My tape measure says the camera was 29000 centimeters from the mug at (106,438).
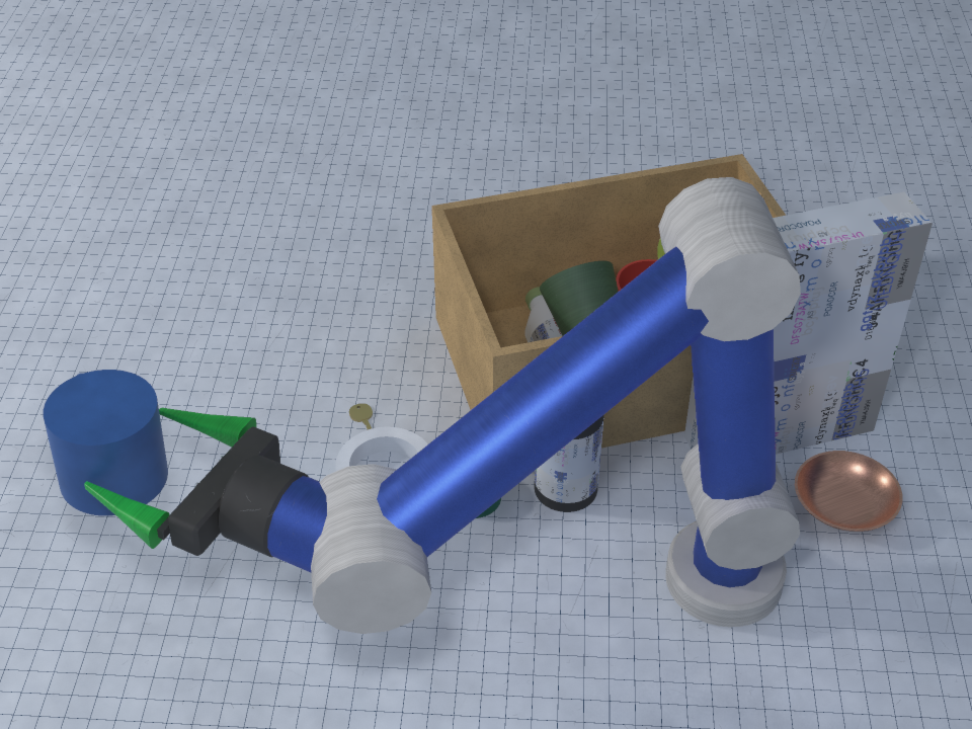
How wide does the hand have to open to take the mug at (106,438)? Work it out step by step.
29000 centimeters can't be right, so I'll go by the picture.
Distance from the camera ~ 109.5 cm
Opposite edges: (52, 451), (162, 433)
Apparent span = sqrt((162 - 52)**2 + (451 - 433)**2) = 111 px
Focal length ~ 1350 px
Actual span = distance from the camera * apparent span / focal length = 109.5 * 111 / 1350 = 9.0 cm
